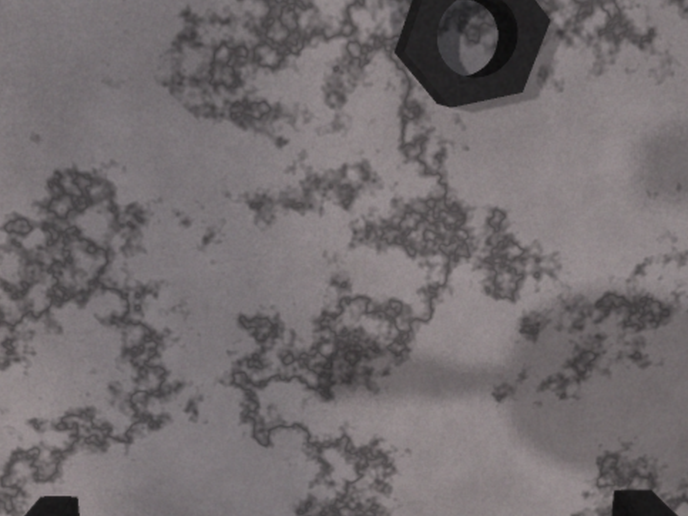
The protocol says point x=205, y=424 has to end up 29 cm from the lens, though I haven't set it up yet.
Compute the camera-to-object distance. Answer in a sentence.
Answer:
The camera sees point x=205, y=424 at a depth of 25.9 cm.
